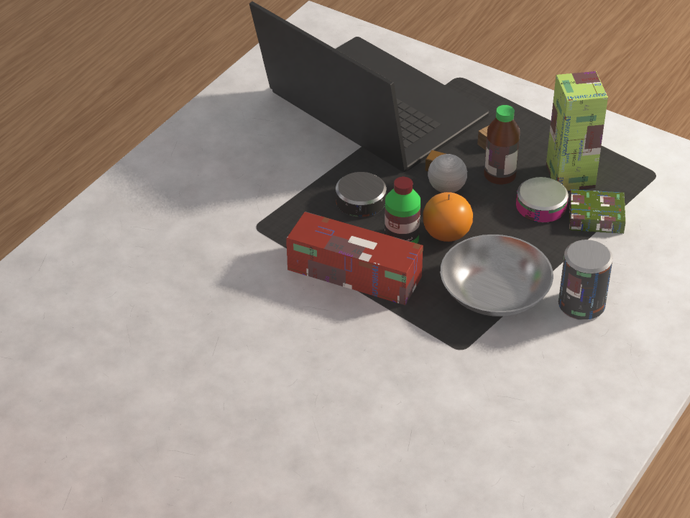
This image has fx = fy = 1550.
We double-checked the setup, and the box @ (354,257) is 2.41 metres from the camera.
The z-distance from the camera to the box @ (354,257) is 2.41 metres.
